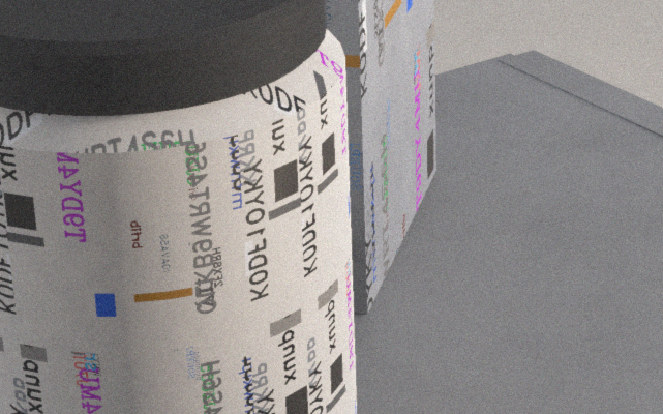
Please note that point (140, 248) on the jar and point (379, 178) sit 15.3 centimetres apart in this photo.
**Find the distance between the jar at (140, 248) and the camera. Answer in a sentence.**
In camera coordinates, the jar at (140, 248) has a depth of 36 centimetres.

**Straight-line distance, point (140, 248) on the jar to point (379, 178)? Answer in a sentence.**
The vector from point (140, 248) on the jar to point (379, 178) has a length of 15.3 centimetres.

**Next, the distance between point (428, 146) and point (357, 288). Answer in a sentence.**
Taking depth into account, point (428, 146) and point (357, 288) are 8 centimetres apart.

